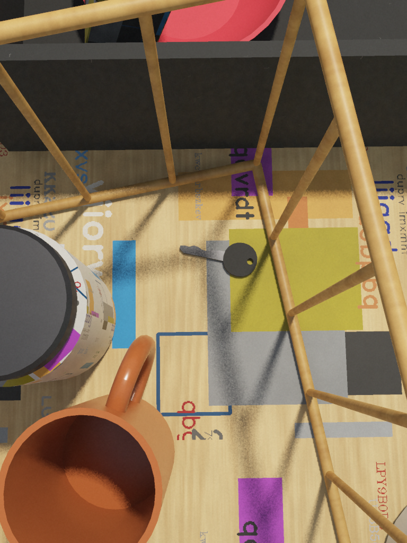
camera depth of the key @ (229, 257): 383 millimeters
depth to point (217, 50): 277 millimeters
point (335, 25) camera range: 405 millimeters
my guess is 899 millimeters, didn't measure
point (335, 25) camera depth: 405 millimeters
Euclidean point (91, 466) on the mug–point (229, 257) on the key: 150 millimeters
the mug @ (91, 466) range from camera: 365 millimeters
